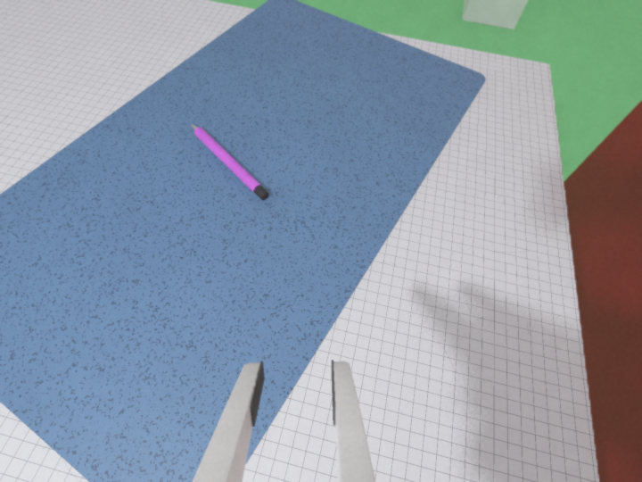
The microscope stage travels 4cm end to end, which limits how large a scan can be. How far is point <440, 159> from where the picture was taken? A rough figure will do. Approximately 42cm.
